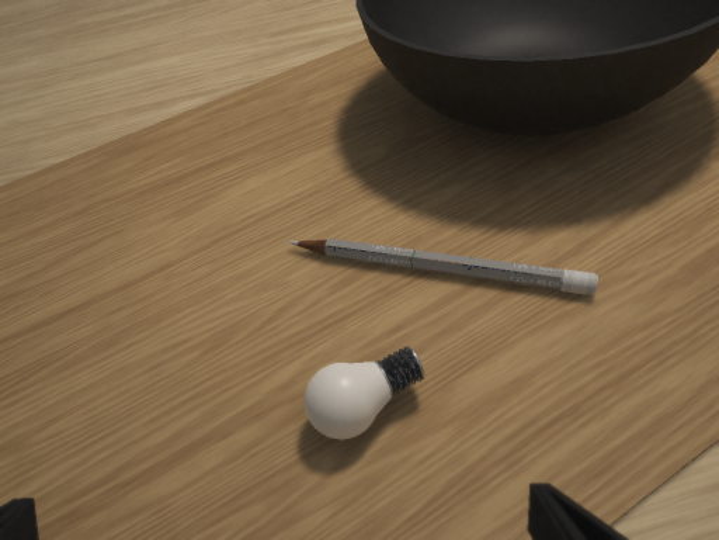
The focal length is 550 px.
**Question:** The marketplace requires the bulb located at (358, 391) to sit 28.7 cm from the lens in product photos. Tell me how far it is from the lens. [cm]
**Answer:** approx. 15.7 cm

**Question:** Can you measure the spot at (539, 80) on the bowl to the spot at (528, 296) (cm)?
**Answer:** approx. 7.8 cm

